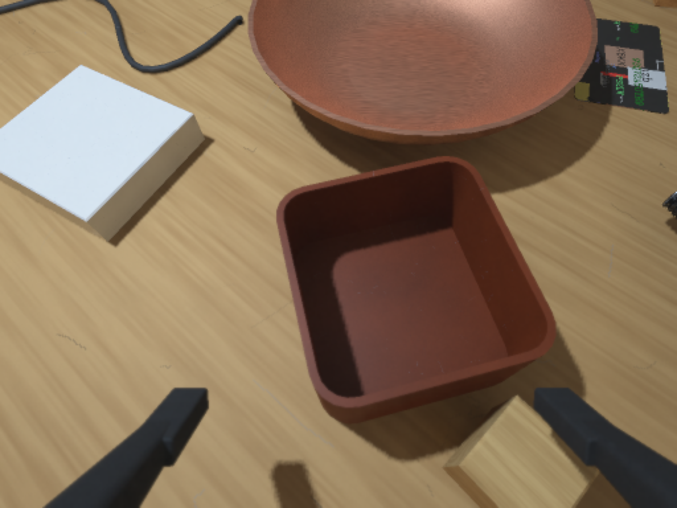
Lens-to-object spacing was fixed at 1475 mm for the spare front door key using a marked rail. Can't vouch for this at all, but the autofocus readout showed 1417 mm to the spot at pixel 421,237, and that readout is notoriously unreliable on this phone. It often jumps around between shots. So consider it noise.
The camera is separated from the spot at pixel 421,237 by 211 mm.
